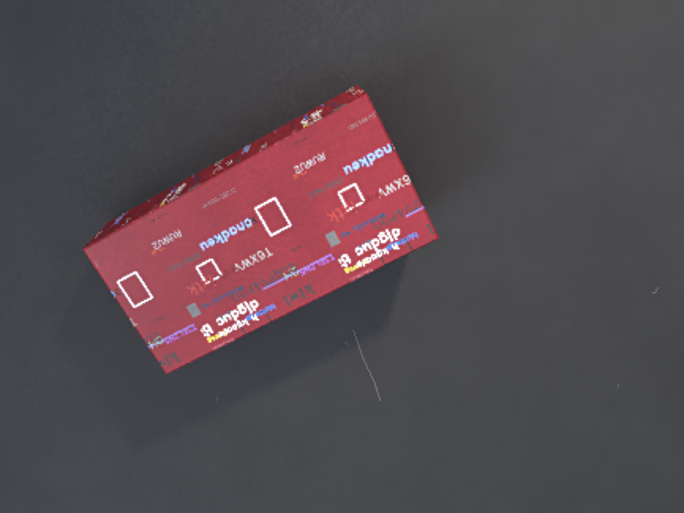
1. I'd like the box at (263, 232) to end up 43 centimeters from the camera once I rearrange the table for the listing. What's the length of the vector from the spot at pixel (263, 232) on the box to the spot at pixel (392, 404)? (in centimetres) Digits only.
12.6
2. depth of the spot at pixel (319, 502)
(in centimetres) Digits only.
35.4
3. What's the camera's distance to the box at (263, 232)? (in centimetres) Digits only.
26.2
